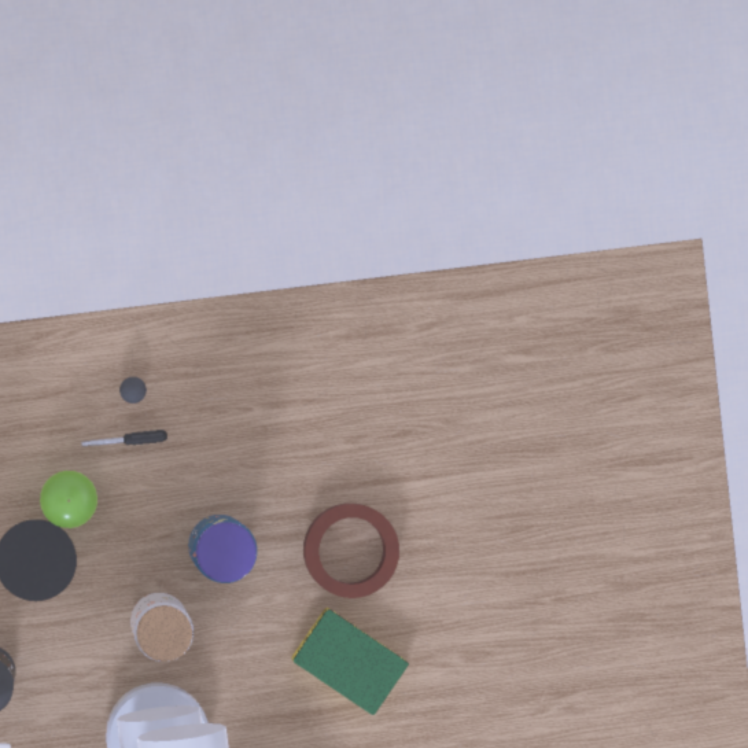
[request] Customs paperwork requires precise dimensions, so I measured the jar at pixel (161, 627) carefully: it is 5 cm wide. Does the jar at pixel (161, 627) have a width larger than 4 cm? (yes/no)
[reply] Yes
